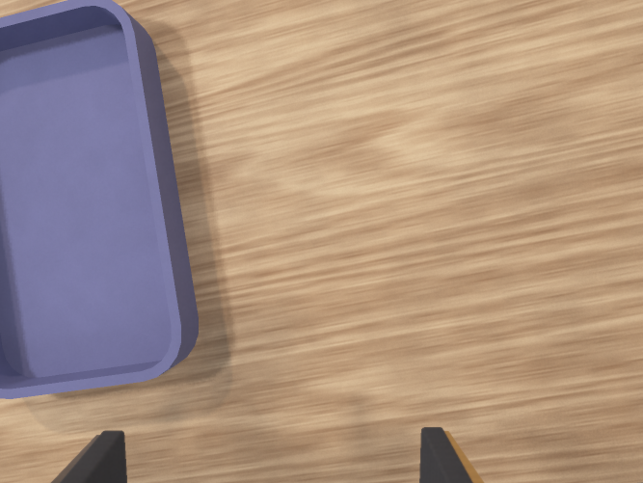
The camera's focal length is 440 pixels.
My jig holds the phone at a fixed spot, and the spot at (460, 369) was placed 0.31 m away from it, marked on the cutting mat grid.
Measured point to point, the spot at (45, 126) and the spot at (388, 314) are 0.304 m apart.
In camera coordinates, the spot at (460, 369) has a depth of 0.31 m.
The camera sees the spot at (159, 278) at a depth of 0.332 m.
